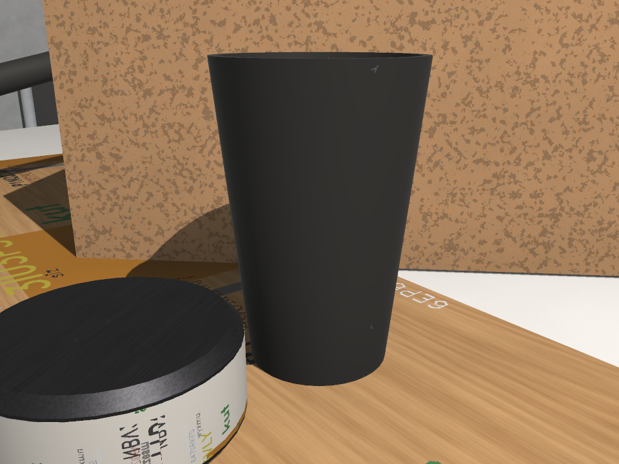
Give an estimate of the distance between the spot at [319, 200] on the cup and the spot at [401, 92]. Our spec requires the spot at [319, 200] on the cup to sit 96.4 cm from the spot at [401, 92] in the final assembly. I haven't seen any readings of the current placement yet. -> Approximately 4.1 cm
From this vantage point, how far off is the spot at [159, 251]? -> Approximately 33.3 cm
